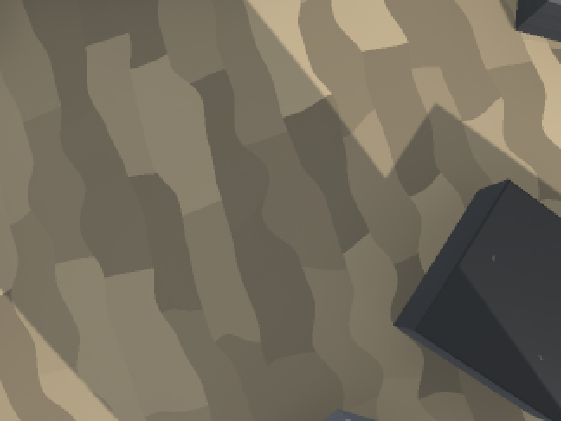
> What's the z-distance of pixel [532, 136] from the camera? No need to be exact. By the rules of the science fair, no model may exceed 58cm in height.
I'd say 26cm.
